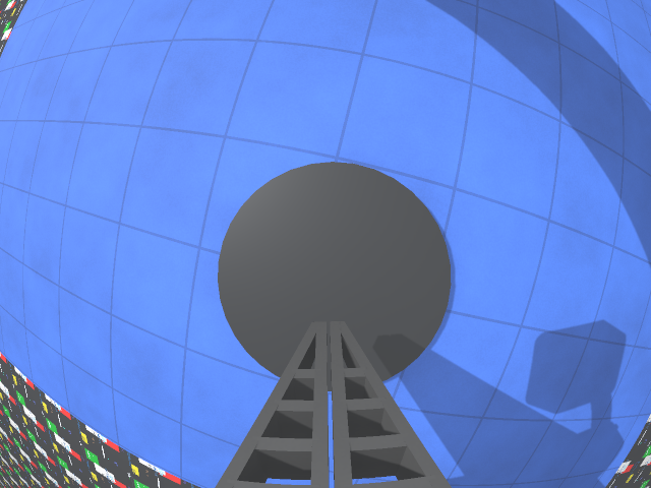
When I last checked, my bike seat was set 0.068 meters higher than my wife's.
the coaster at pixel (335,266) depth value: 0.118 meters
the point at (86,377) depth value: 0.14 meters
